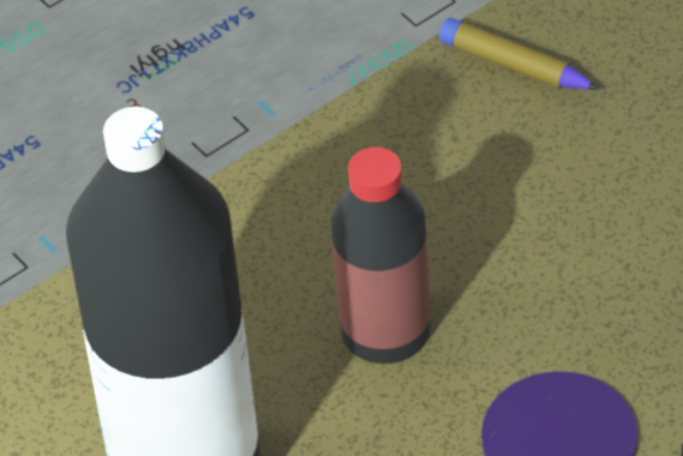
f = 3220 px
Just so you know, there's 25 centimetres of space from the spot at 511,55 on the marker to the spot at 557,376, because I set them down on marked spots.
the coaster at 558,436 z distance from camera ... 188 centimetres
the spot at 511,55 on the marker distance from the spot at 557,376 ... 25 centimetres
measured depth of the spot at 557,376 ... 191 centimetres
